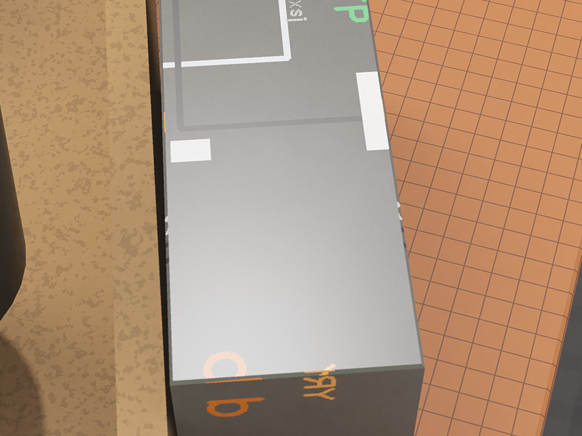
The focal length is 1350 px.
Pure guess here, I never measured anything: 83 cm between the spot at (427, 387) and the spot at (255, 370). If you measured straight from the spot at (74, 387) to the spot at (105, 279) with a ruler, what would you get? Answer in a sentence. The segment joining the spot at (74, 387) and the spot at (105, 279) has a length of 3.9 cm.
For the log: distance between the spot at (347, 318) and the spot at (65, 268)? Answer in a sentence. The segment joining the spot at (347, 318) and the spot at (65, 268) has a length of 14.2 cm.
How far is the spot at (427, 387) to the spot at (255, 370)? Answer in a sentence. The segment joining the spot at (427, 387) and the spot at (255, 370) has a length of 11.6 cm.
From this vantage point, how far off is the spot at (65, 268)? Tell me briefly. The depth of the spot at (65, 268) is 43.3 cm.
